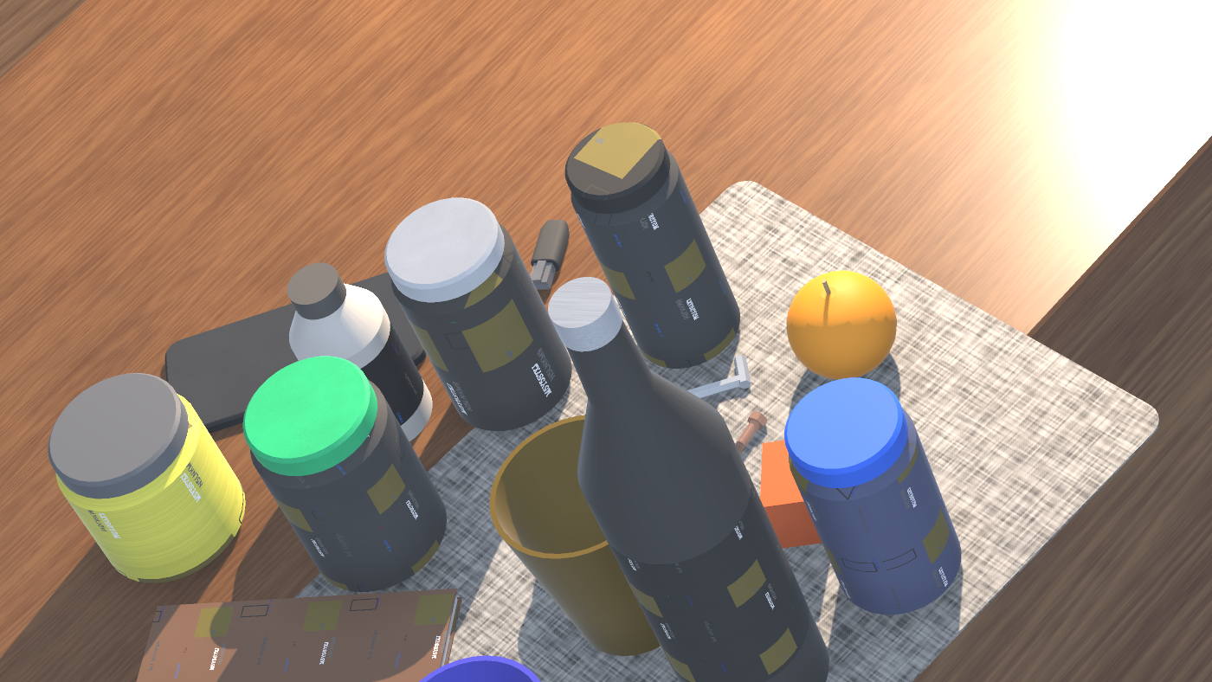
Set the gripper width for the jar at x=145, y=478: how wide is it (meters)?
about 0.08m

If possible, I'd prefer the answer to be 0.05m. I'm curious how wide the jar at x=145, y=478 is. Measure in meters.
about 0.08m

